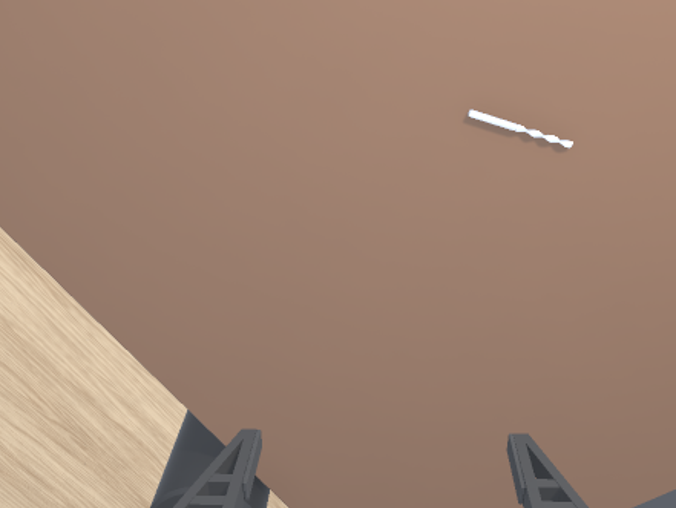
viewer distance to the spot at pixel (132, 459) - 52.6 inches
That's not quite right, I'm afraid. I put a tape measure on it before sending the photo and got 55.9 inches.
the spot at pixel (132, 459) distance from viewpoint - 55.9 inches
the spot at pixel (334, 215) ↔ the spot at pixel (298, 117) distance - 2.7 inches
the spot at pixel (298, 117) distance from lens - 16.2 inches
